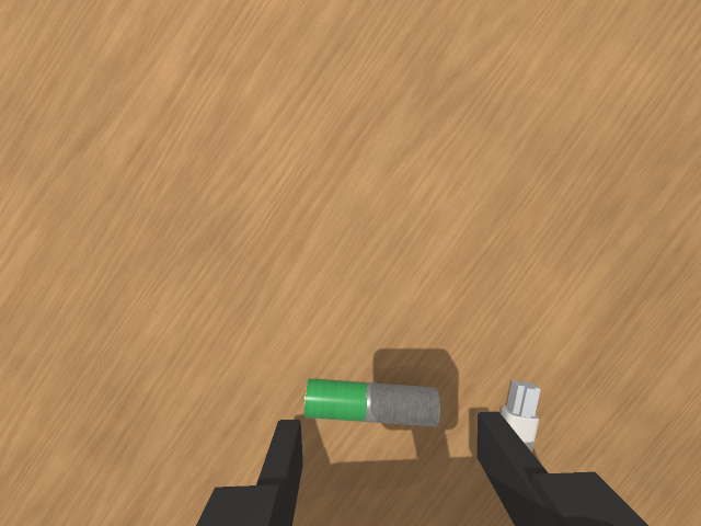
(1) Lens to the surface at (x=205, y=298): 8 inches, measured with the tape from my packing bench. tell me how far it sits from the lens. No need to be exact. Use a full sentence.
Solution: The range from the camera to the surface at (x=205, y=298) is 8 inches.
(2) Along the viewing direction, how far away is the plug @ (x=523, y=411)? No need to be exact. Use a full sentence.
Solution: The range from the camera to the plug @ (x=523, y=411) is 8 inches.
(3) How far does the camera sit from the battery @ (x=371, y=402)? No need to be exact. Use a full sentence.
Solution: The battery @ (x=371, y=402) sits 8 inches from the camera.
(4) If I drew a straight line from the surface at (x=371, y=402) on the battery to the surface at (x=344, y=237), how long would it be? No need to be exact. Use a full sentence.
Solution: Measured in 3D, the distance from the surface at (x=371, y=402) on the battery to the surface at (x=344, y=237) is 4 inches.
